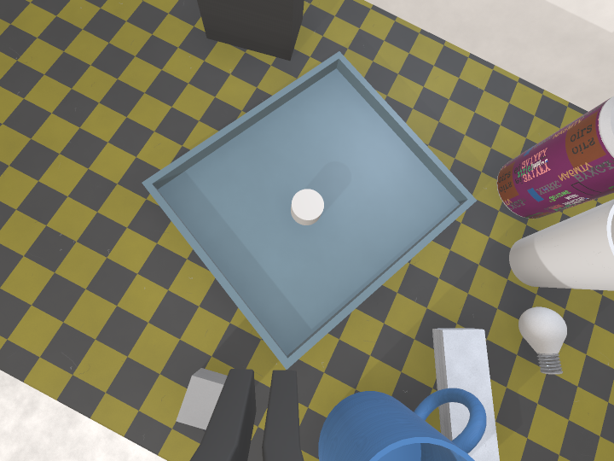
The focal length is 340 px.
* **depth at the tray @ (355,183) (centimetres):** 33.4
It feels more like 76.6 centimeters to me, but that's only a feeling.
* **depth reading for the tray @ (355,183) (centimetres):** 33.4
